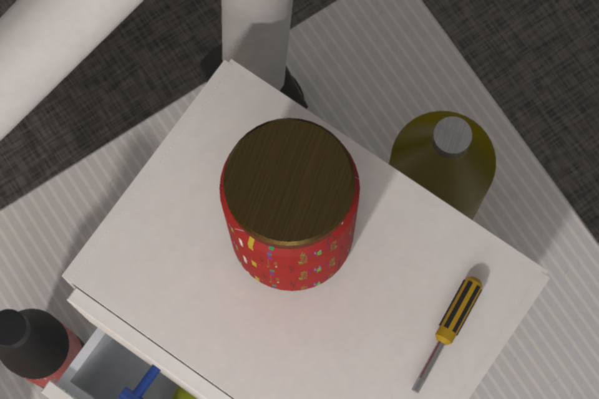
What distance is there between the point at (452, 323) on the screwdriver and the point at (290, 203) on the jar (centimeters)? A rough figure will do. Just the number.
19
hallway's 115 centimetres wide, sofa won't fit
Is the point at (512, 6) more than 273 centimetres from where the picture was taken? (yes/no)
No
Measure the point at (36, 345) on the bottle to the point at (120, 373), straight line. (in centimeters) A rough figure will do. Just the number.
8
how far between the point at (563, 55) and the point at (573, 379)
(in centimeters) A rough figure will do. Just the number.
87
